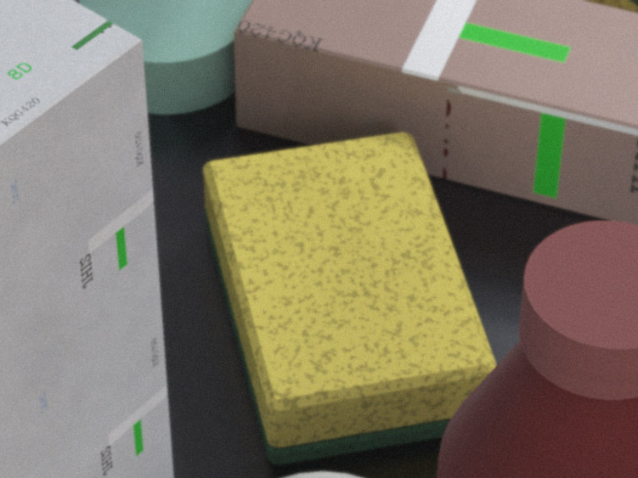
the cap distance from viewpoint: 645 mm
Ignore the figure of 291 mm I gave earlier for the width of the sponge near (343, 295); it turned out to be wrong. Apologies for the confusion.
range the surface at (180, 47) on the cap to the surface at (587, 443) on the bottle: 286 mm
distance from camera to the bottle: 391 mm
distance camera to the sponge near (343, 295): 575 mm
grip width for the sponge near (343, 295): 61 mm
